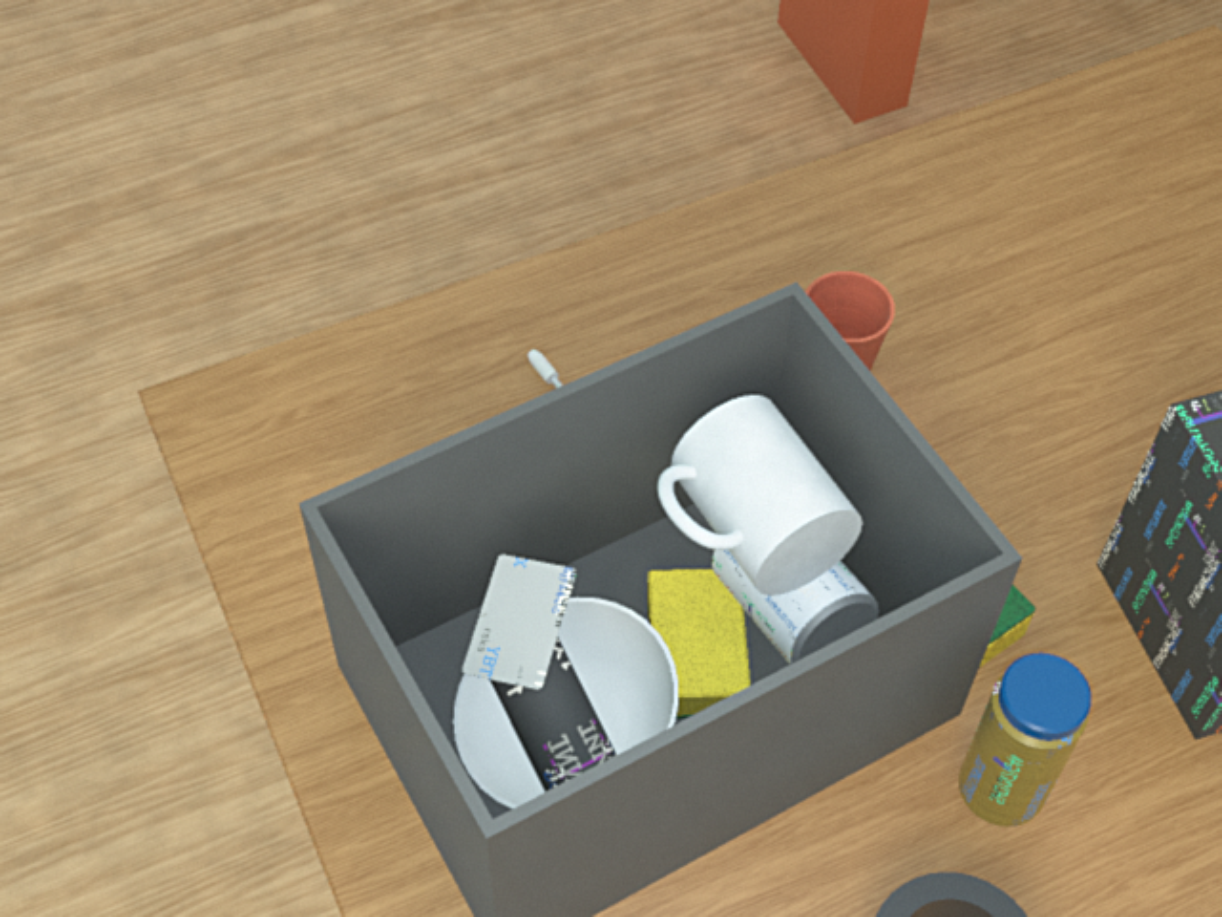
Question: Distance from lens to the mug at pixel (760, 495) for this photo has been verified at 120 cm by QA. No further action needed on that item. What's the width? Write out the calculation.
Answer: Distance = 120.0 cm (from the question)
Edge pixels: (694, 426), (815, 580)
Apparent size = sqrt((815 - 694)^2 + (580 - 426)^2) = 196 px
Focal length ≈ 1750 px
Real size = distance * apparent size / focal length = 120.0 * 196 / 1750 = 13.4 cm
